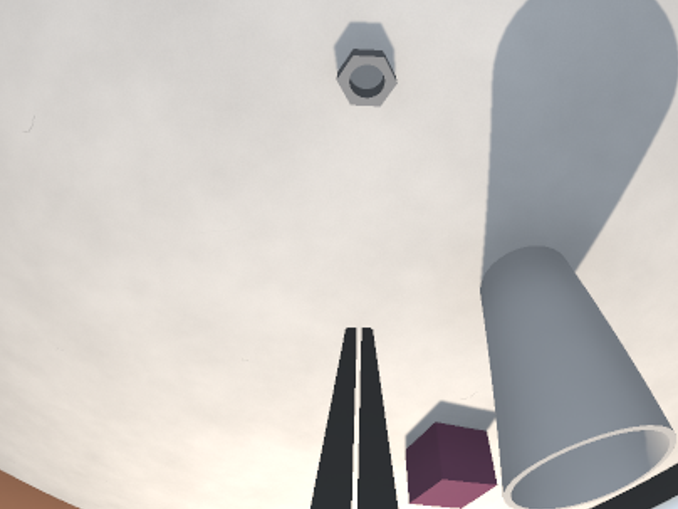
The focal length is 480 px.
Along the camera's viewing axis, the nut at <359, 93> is 6.8 in out.
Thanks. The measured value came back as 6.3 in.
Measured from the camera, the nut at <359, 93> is 6.3 in away.
